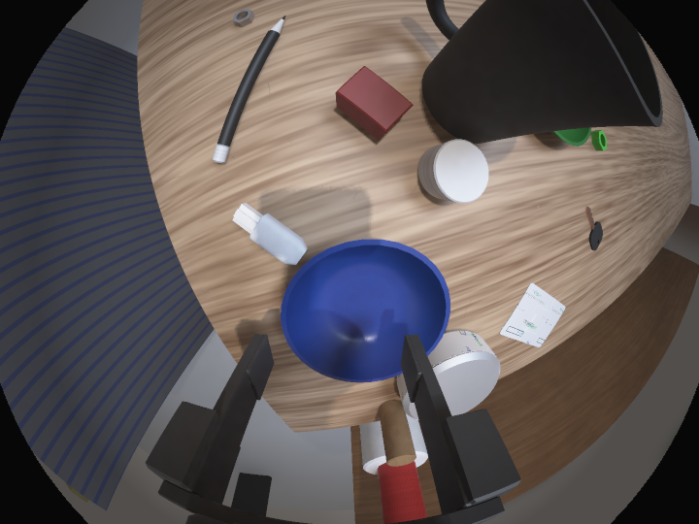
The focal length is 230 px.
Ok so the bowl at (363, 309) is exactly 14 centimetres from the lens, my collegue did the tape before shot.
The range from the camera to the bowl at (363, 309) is 14 centimetres.
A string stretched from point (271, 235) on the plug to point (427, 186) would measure 8.6 centimetres.
